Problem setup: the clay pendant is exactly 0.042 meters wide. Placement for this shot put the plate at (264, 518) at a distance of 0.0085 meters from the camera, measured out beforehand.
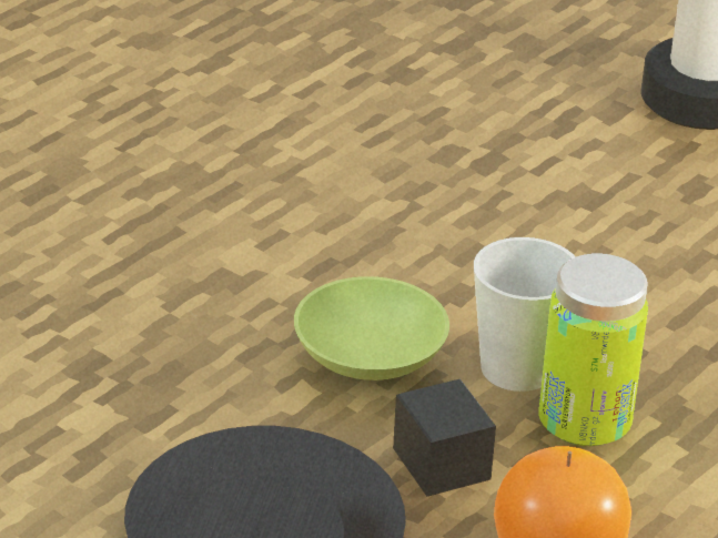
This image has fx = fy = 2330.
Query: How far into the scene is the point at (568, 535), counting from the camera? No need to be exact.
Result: The depth is 1.4 meters.
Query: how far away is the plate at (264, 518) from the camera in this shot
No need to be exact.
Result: That 0.0085 meters doesn't fit this picture. I'd estimate 1.4 meters.
